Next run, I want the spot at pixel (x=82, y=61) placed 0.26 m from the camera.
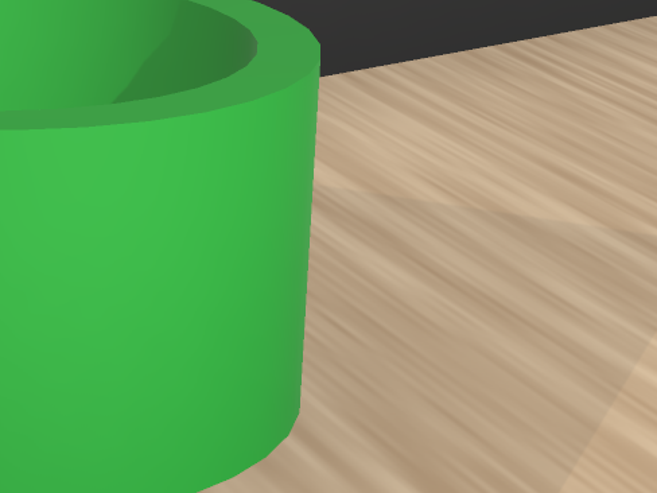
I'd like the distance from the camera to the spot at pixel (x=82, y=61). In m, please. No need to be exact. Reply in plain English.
0.35 m or so.
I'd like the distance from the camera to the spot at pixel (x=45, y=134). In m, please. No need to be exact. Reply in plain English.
The spot at pixel (x=45, y=134) sits about 0.27 m away.
